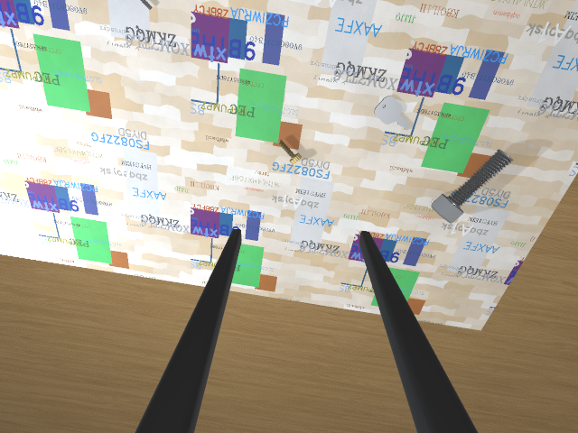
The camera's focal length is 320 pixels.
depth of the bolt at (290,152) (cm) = 36.1
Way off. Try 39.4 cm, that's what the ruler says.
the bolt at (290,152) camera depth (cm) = 39.4
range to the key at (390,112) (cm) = 37
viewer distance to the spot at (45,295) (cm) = 159
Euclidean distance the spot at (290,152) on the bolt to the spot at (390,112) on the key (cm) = 12.7
